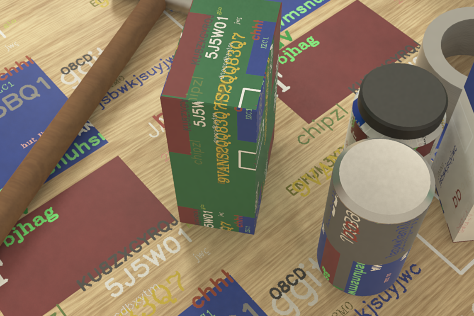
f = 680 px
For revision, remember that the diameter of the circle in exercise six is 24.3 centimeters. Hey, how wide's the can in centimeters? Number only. 6.3
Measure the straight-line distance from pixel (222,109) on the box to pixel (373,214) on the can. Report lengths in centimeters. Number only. 11.4
